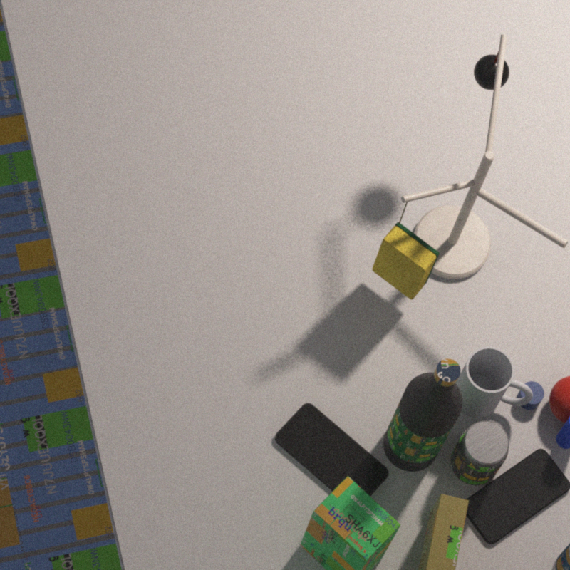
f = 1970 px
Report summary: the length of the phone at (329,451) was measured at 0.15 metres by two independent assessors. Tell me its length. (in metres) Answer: 0.15 meters
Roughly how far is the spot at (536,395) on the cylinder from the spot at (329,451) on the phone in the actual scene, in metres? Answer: Around 0.29 meters
